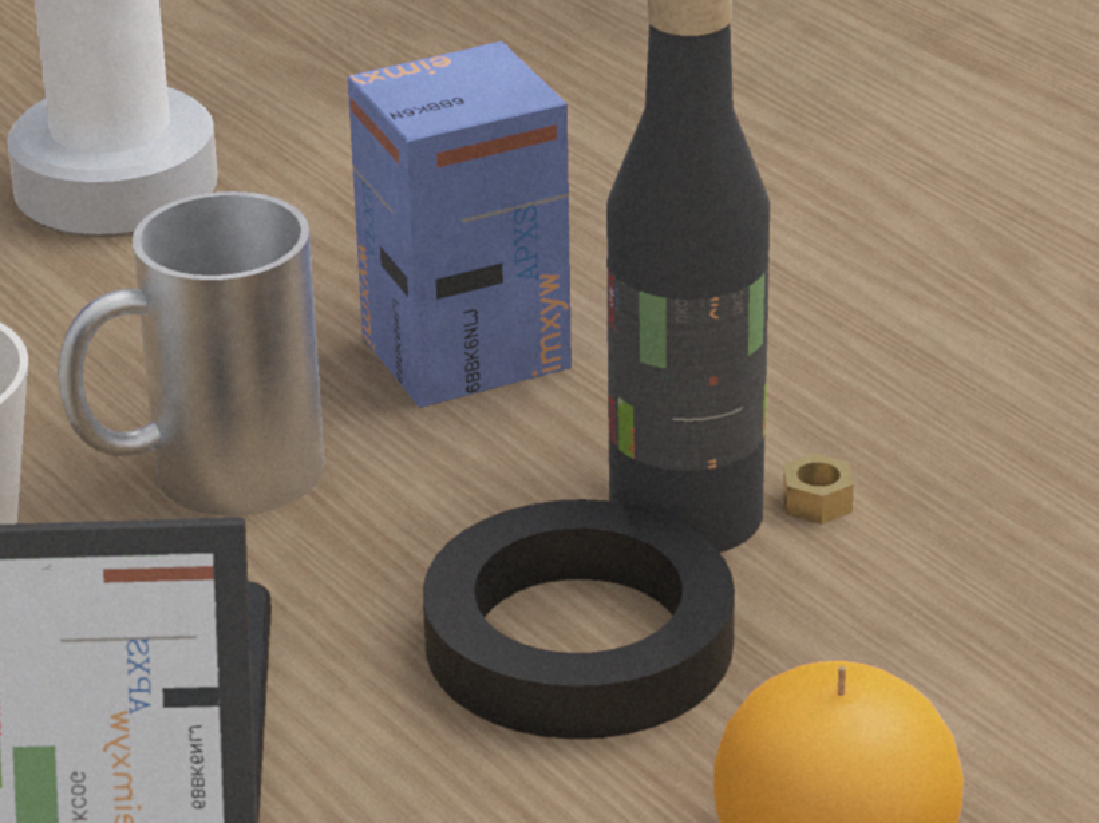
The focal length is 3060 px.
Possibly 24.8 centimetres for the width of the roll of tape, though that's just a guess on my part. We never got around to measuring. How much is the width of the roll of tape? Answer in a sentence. The roll of tape measures 11.1 centimetres across.
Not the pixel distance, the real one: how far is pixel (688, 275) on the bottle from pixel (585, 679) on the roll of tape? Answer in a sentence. The direct distance between pixel (688, 275) on the bottle and pixel (585, 679) on the roll of tape works out to 15.1 centimetres.
